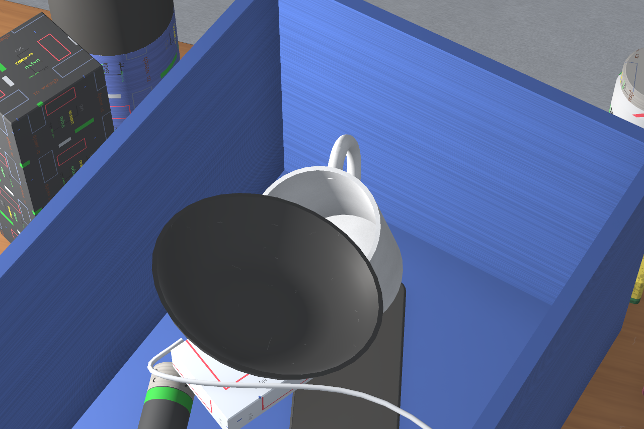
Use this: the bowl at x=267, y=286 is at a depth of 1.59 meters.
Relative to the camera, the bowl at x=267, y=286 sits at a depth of 1.59 meters.
